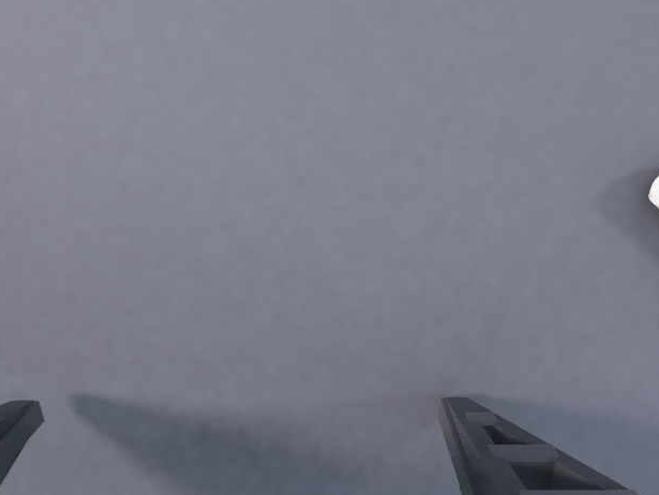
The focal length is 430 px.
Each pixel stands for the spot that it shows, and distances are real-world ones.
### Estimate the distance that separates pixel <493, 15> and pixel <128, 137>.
roughly 6.3 cm

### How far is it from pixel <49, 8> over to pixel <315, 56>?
It comes to 4.3 cm.

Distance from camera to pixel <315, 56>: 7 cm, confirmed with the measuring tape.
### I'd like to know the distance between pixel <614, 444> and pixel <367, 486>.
It comes to 5.4 cm.

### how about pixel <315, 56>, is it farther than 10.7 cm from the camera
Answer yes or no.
no

